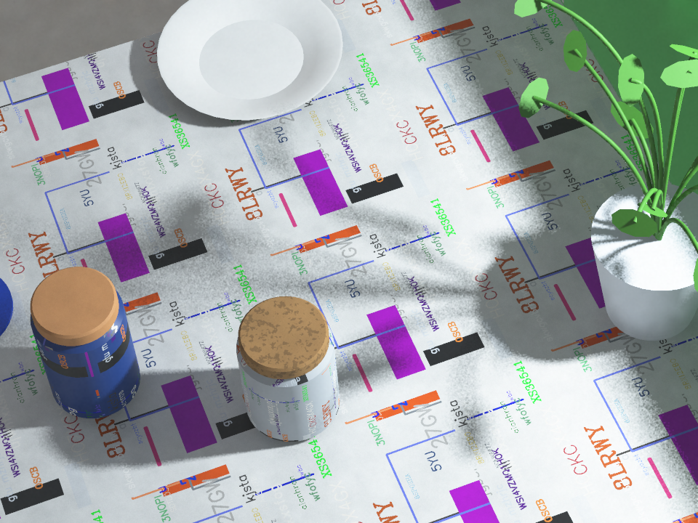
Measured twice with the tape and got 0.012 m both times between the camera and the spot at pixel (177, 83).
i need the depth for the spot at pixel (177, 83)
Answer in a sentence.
Roughly 1.98 m. The 0.012 m figure must have the wrong number or unit.
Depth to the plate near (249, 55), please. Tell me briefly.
Roughly 2.01 m from the viewpoint.
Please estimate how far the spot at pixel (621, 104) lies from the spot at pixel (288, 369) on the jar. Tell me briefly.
About 0.35 m.
